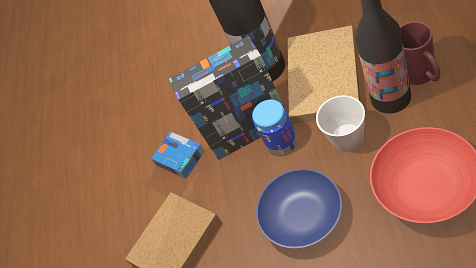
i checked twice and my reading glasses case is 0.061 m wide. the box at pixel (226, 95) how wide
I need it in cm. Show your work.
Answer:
Distance ≈ 115.5 cm
Edge pixels: (192, 120), (270, 77)
Span in pixels = √((270 - 192)² + (120 - 77)²) = 89 px
Focal length ≈ 640 px
Physical span = distance × span in pixels / focal length = 115.5 × 89 / 640 = 16.1 cm
